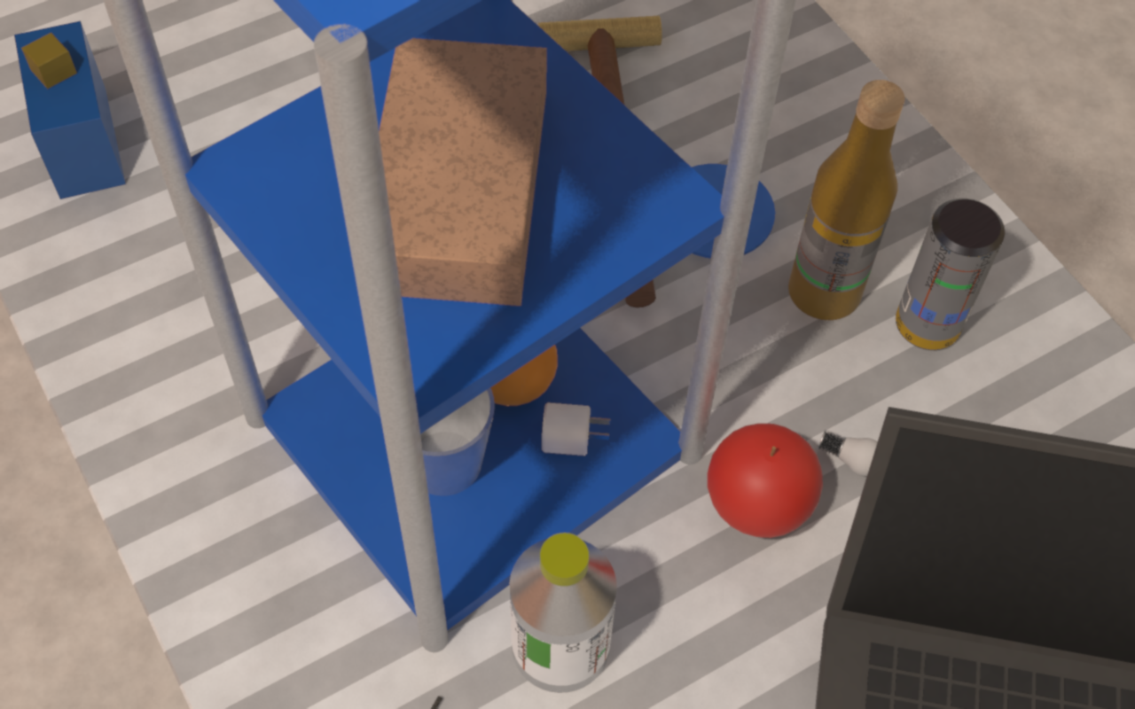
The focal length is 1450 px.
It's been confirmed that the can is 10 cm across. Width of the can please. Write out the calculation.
Actual span = 10.0 cm (from the question)
Answer: 10.0 cm
